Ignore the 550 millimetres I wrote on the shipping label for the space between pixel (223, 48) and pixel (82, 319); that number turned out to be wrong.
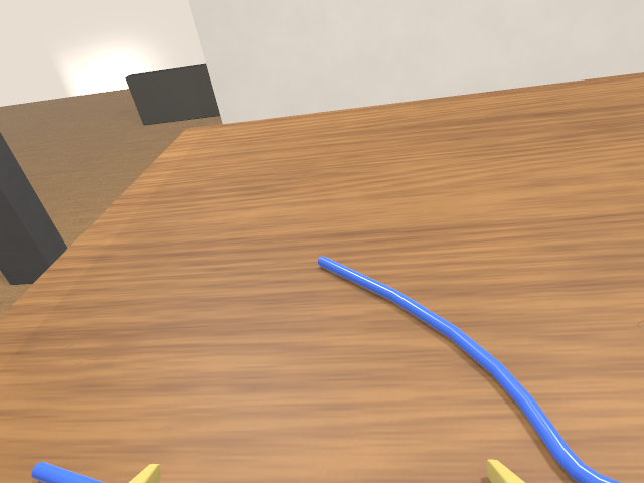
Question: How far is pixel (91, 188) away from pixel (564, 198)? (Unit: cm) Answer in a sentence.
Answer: The vector from pixel (91, 188) to pixel (564, 198) has a length of 257.5 cm.

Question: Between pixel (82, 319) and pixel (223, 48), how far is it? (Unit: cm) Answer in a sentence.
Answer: Measured in 3D, the distance from pixel (223, 48) to pixel (82, 319) is 44.8 cm.

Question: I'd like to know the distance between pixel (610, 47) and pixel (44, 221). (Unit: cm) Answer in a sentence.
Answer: Measured point to point, pixel (610, 47) and pixel (44, 221) are 174.2 cm apart.

